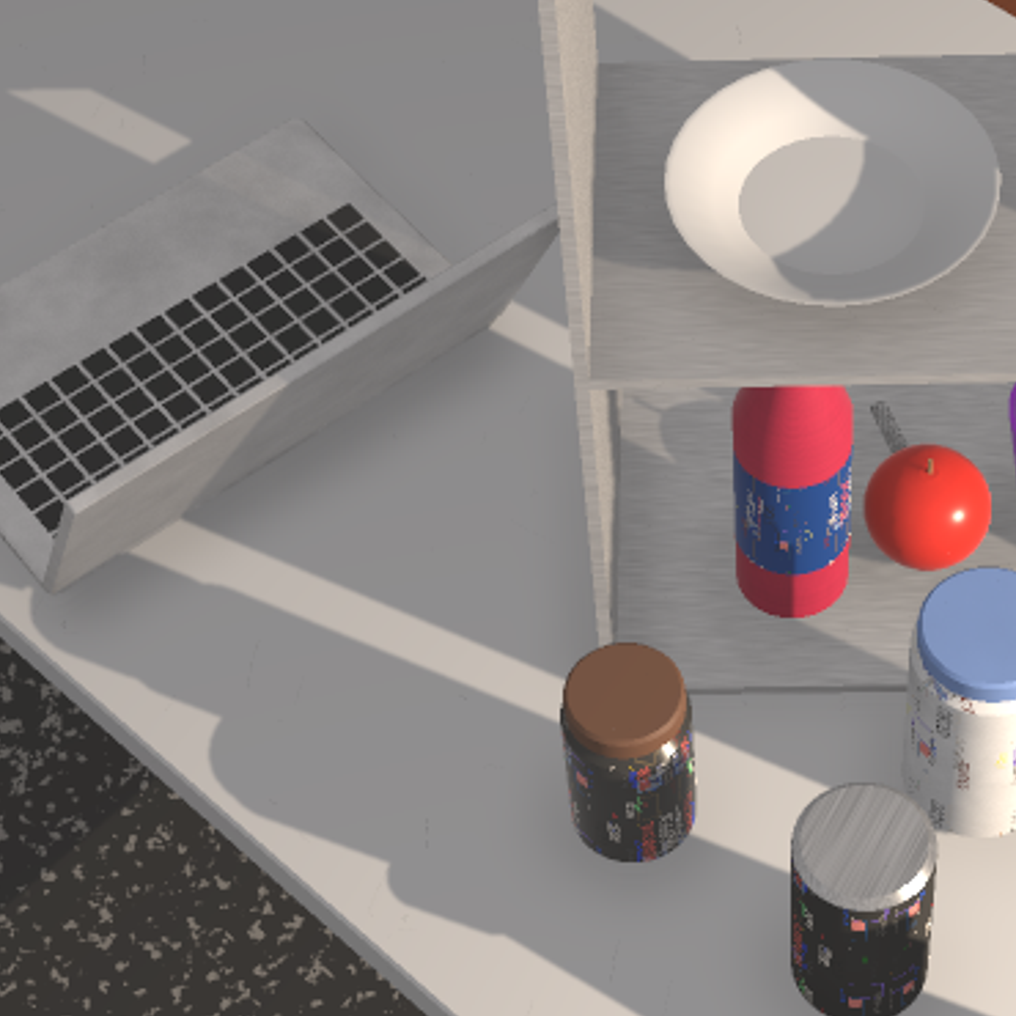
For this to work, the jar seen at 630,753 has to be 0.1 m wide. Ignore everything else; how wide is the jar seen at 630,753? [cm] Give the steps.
Depth ≈ 134.4 cm
Edges: (566, 757), (692, 747)
Span in the image = √((692 - 566)² + (757 - 747)²) = 126 px
Focal length ≈ 2830 px
True span = depth · span in the image / focal length = 134.4 · 126 / 2830 = 6.0 cm
